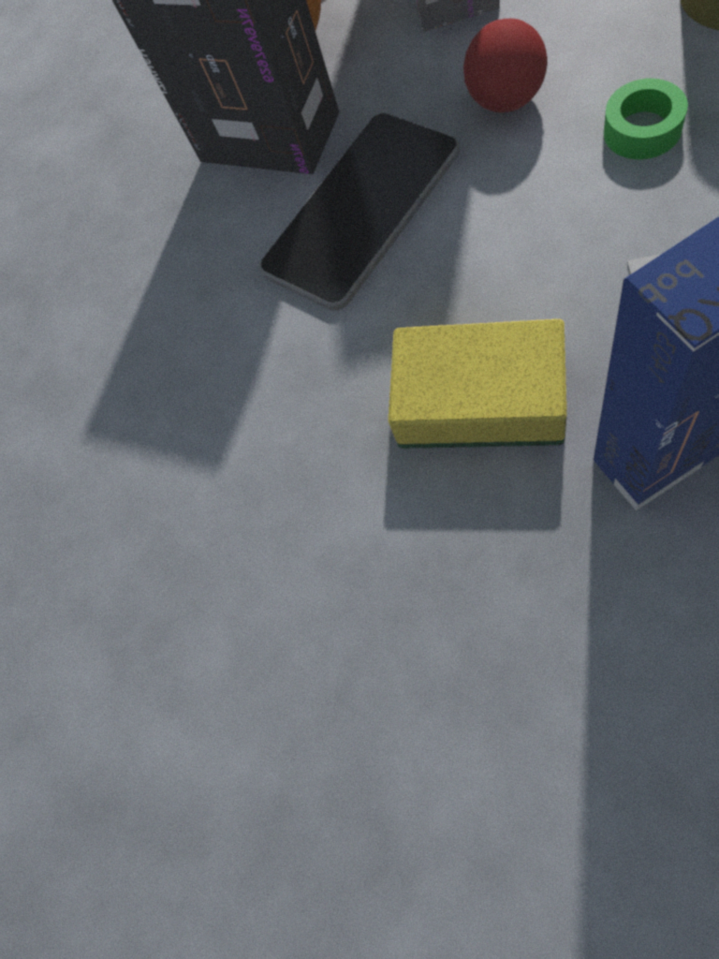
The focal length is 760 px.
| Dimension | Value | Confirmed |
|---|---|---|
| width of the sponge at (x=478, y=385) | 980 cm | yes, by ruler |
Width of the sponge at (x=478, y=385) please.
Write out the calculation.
980 cm can't be right, so I'll go by the picture.
Distance ~ 42.6 cm
Edges: (391, 385), (566, 381)
Size in the image = sqrt((566 - 391)**2 + (385 - 381)**2) = 175 px
True size = distance * size in the image / focal length = 42.6 * 175 / 760 = 9.8 cm
